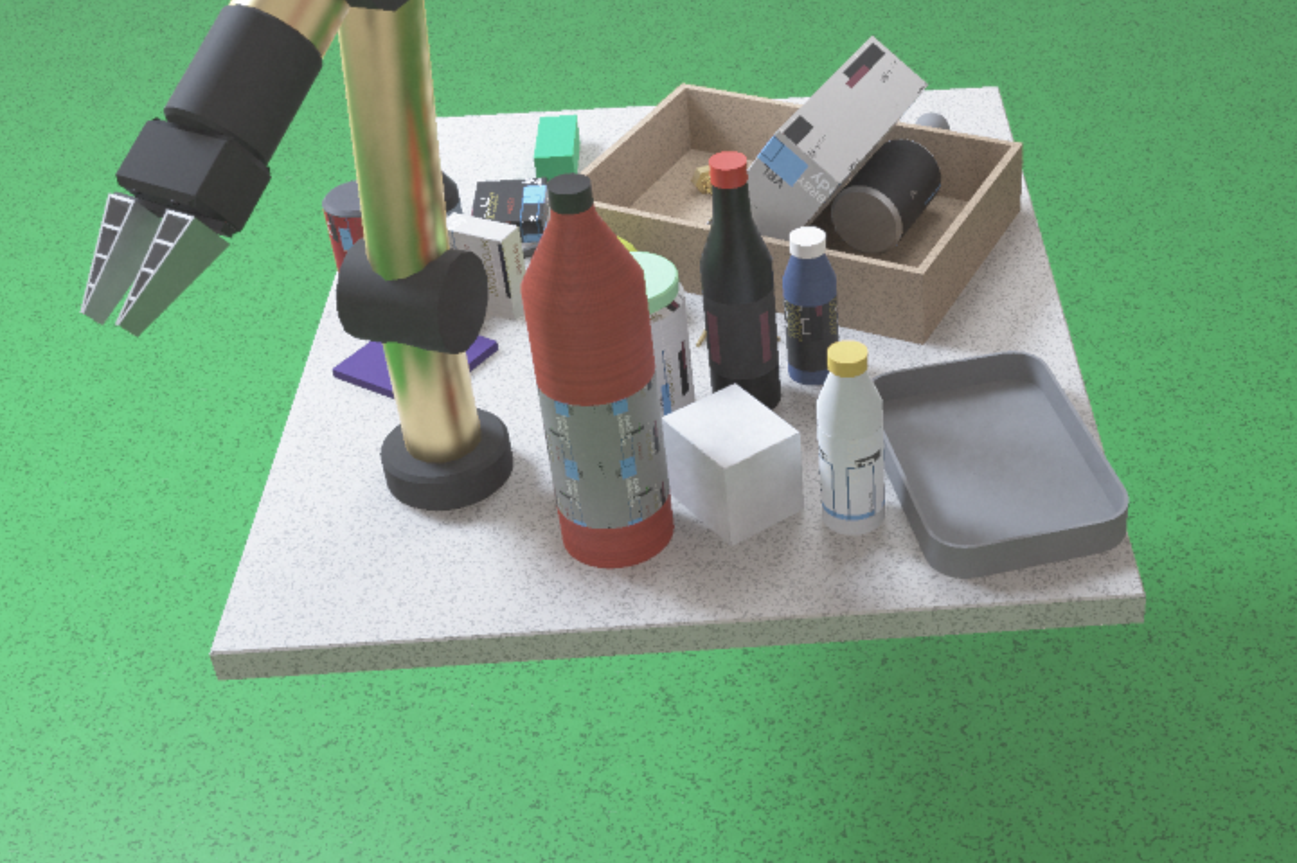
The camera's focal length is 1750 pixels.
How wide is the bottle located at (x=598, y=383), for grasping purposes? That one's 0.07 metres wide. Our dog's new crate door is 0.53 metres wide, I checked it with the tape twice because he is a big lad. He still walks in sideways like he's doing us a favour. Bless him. 0.07 metres
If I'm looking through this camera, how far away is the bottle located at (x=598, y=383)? ~1.03 metres
